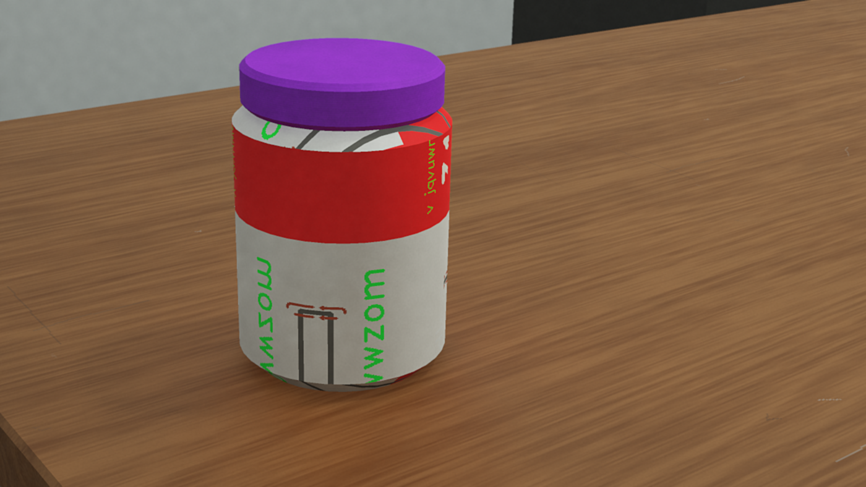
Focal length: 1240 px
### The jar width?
2.8 inches

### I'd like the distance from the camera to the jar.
15.1 inches

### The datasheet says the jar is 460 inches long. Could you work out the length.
About 4.7 inches, going by the photo. Is 460 inches a typo?

